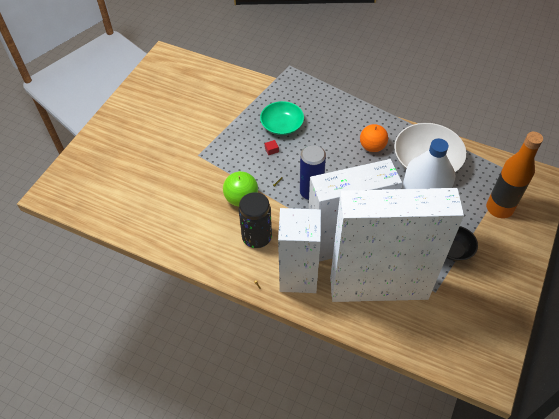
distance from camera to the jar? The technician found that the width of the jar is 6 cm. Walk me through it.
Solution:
Real size = 6.0 cm, as given
Endpoints: (240, 221), (271, 218)
Size in pixels = sqrt((271 - 240)**2 + (221 - 218)**2) = 31 px
Focal length ~ 610 px
Distance from the camera = focal length * real size / size in pixels = 610 * 6.0 / 31 = 118.1 cm
